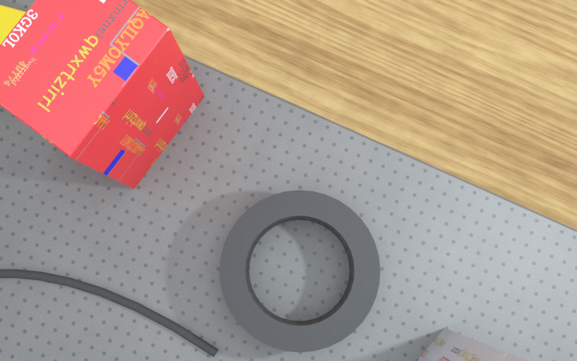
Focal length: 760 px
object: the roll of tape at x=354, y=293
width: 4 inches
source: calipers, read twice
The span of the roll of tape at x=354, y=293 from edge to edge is 4 inches.
